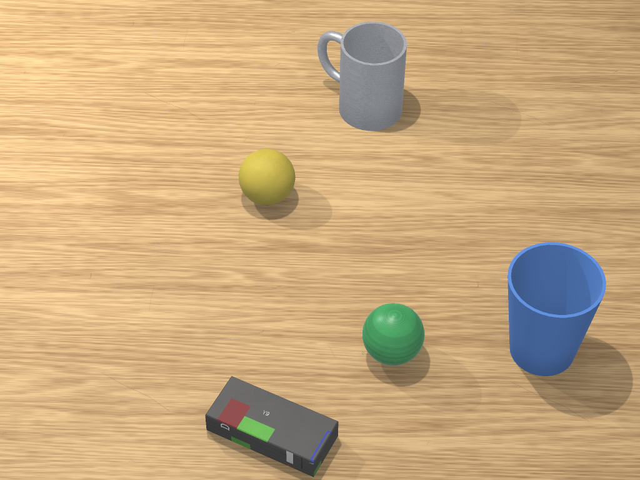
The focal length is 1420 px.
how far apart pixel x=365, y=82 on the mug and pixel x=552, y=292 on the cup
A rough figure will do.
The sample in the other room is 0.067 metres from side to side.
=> 0.3 metres.
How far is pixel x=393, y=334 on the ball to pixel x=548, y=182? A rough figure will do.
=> 0.3 metres.
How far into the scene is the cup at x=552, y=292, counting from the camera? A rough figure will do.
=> 1.3 metres.
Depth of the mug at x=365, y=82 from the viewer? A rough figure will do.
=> 1.5 metres.
